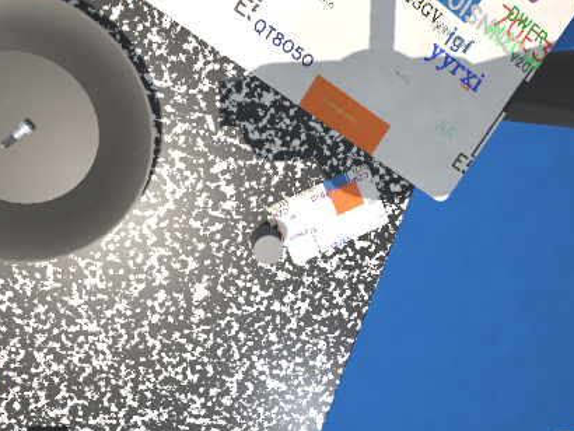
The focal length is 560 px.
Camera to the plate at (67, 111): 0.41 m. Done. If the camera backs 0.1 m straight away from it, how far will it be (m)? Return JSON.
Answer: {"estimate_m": 0.51}
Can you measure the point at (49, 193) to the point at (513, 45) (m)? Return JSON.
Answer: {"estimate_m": 0.377}
